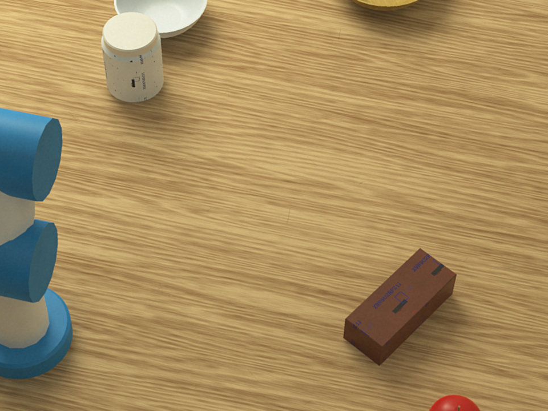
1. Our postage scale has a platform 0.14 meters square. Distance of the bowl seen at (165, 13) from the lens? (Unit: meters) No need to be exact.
2.1 meters
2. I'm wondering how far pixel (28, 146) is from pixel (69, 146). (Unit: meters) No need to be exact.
0.5 meters
